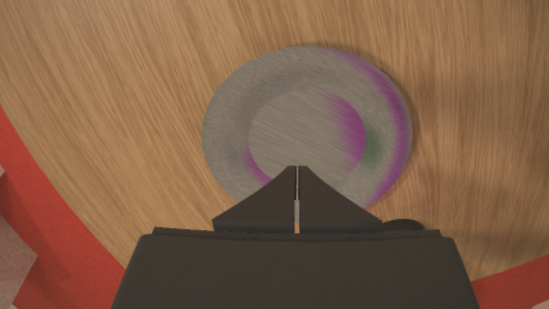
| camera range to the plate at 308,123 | 280 millimetres |
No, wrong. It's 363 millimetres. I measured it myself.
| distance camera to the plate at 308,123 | 363 millimetres |
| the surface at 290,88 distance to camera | 337 millimetres |
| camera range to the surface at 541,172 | 386 millimetres |
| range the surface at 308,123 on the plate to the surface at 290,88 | 50 millimetres |
